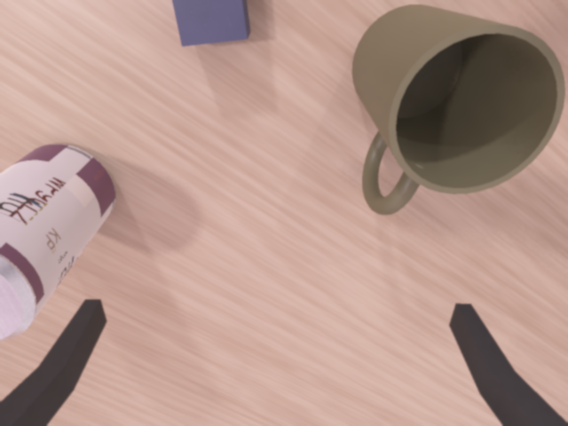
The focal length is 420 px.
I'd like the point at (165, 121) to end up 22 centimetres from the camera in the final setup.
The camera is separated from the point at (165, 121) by 28 centimetres.
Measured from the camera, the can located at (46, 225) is 22 centimetres away.
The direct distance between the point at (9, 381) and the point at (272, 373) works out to 26 centimetres.
